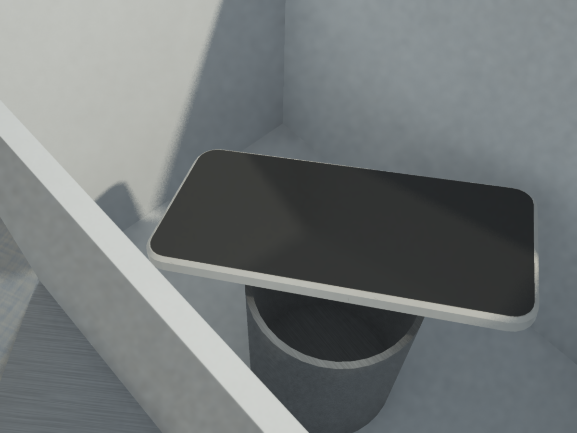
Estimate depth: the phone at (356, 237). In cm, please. About 26.9cm.
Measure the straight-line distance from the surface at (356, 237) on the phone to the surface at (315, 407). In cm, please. About 8.4cm.
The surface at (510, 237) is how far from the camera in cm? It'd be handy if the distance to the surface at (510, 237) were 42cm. About 26.5cm.
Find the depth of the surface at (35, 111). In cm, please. About 29.5cm.
